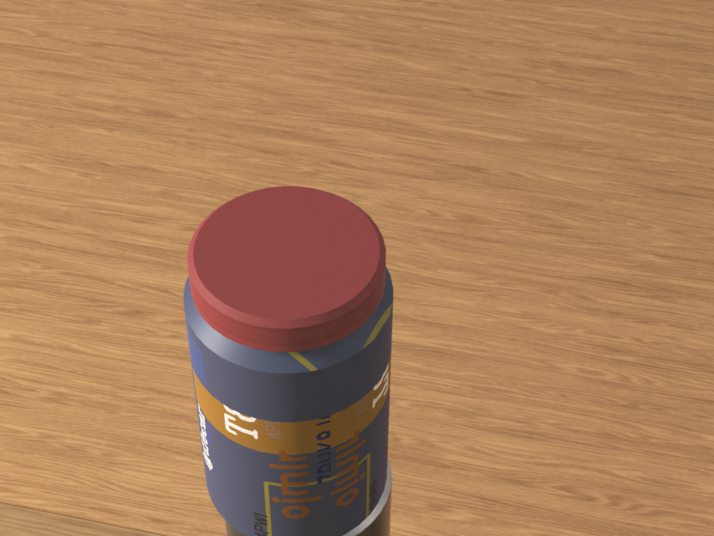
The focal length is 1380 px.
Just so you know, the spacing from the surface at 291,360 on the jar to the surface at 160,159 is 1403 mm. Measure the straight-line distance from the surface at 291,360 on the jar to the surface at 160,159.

According to the information above, 1403 mm.

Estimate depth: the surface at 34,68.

1892 mm from the camera.

